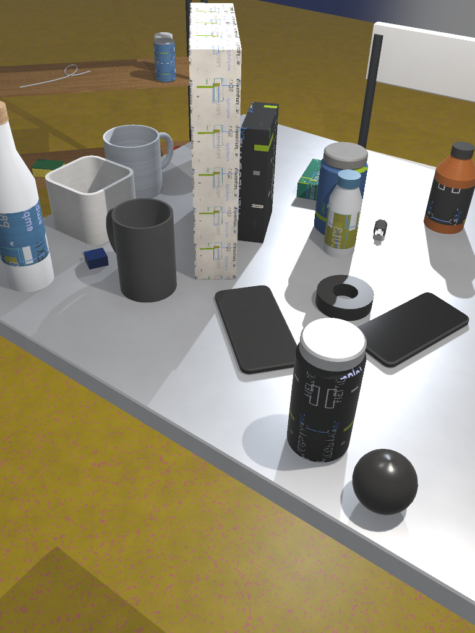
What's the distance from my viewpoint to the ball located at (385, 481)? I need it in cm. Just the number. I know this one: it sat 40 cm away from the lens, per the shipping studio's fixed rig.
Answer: 40
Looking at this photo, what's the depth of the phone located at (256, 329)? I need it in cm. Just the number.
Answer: 56.2
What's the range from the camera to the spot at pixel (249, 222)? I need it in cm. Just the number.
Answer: 67
